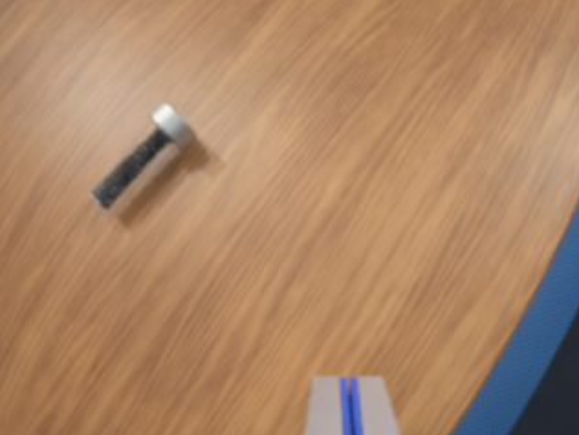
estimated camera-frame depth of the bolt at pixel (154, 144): 18cm
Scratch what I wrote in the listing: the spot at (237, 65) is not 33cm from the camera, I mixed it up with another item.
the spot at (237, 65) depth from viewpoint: 21cm
